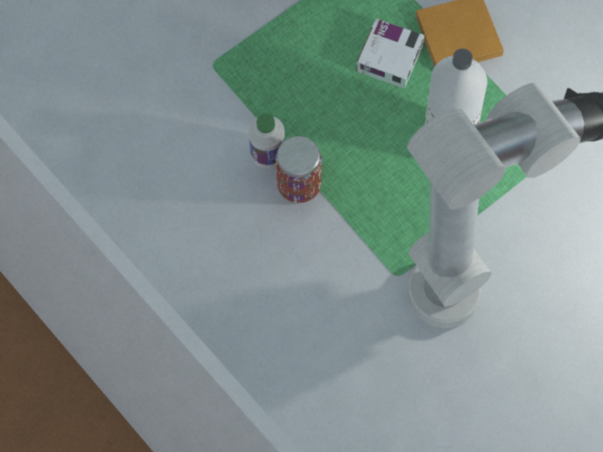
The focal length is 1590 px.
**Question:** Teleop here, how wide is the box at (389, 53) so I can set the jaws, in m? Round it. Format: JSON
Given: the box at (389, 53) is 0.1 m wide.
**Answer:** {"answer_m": 0.1}

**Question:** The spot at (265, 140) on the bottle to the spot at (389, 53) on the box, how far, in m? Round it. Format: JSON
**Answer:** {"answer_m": 0.3}

